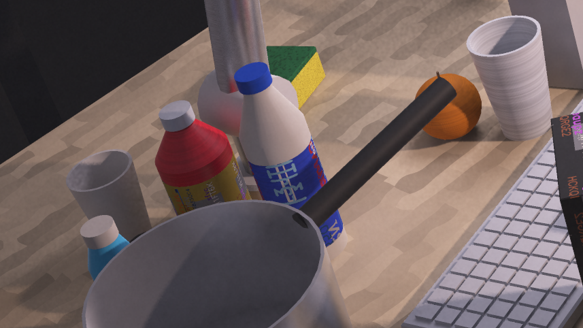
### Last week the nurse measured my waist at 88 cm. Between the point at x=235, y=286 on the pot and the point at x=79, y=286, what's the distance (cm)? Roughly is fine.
20 cm

